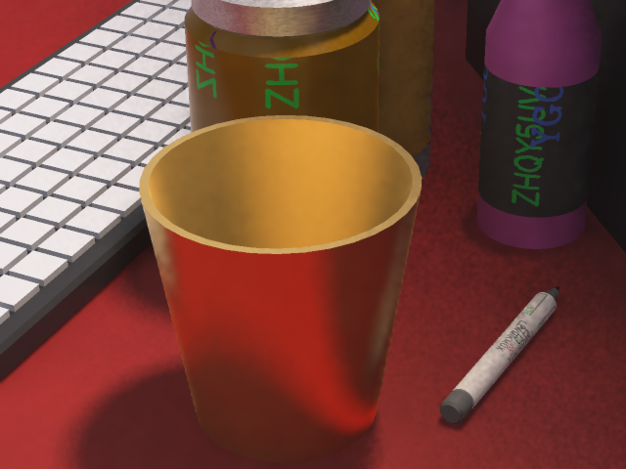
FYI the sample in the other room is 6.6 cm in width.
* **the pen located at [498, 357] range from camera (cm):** 56.1
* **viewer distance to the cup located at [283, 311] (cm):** 48.2
